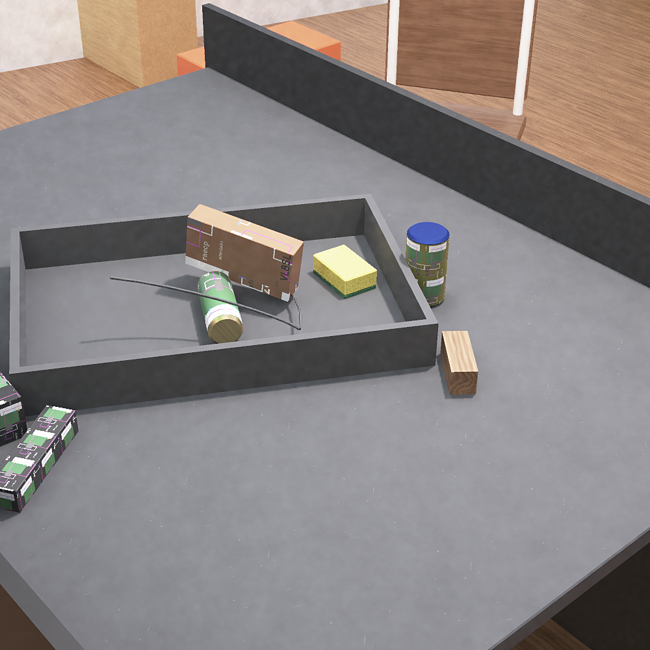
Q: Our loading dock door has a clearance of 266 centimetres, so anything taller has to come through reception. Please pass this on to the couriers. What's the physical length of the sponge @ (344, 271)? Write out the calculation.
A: Distance from the camera ≈ 188.5 cm
Opposite edges: (321, 252), (368, 290)
Apparent span = √((368 − 321)² + (290 − 252)²) = 60 px
Focal length ≈ 1170 px
Real span = distance from the camera × apparent span / focal length = 188.5 × 60 / 1170 = 9.7 cm
